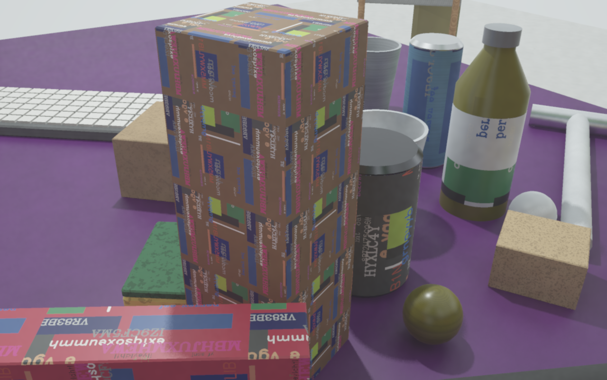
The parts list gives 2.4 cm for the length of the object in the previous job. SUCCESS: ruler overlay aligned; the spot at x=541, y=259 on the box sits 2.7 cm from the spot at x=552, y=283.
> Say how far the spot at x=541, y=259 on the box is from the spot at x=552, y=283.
Using the given value, 2.7 cm.
